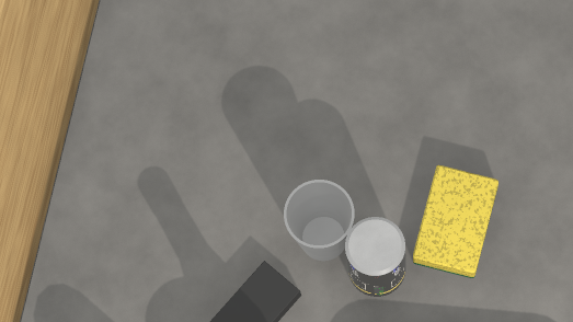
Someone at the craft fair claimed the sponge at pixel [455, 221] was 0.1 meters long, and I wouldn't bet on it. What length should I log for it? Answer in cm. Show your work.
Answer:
Distance from the camera ≈ 226.0 cm
Edge pixels: (442, 270), (468, 172)
Size in the image = √((468 − 442)² + (270 − 172)²) = 101 px
Focal length ≈ 1990 px
True size = distance from the camera × size in the image ÷ focal length = 226.0 × 101 ÷ 1990 = 11.5 cm
